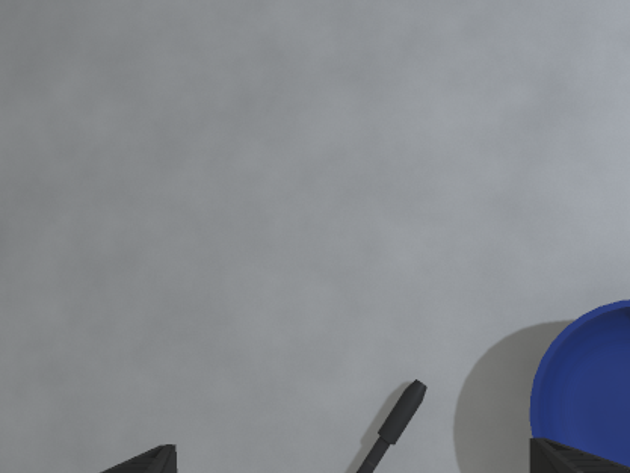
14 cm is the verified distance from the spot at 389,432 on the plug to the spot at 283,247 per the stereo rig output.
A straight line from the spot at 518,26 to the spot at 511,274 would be 18 cm long.
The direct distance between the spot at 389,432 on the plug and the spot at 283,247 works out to 14 cm.
